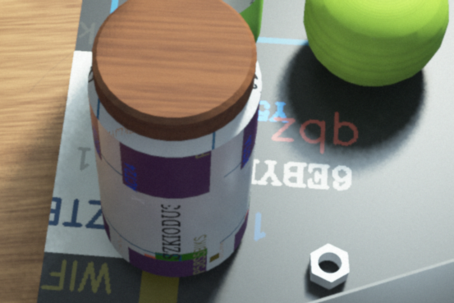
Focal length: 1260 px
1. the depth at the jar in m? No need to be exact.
0.46
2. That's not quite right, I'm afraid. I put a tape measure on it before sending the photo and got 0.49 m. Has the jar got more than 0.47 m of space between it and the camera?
Yes.
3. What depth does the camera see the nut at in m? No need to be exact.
0.6
